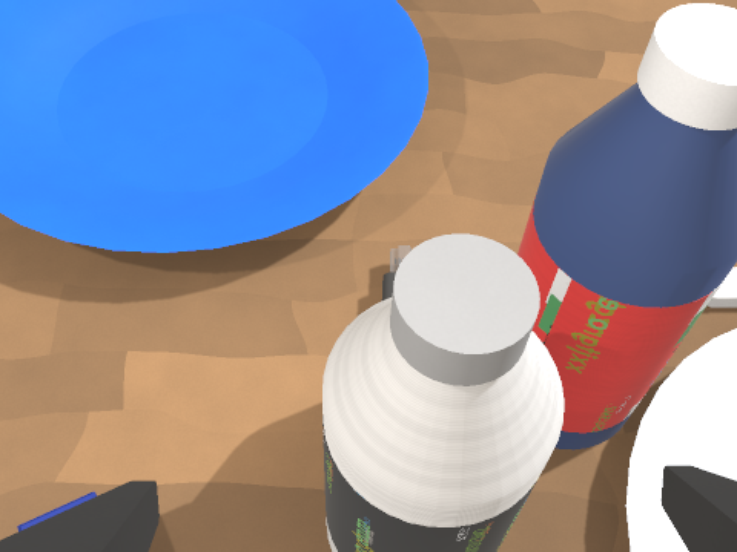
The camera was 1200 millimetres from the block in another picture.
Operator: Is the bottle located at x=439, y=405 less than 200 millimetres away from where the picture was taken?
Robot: Yep.
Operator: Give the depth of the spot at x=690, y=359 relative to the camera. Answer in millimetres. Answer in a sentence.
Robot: I'd say 296 millimetres.
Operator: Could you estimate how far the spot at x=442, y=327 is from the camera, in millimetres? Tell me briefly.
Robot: Somewhere near 153 millimetres.
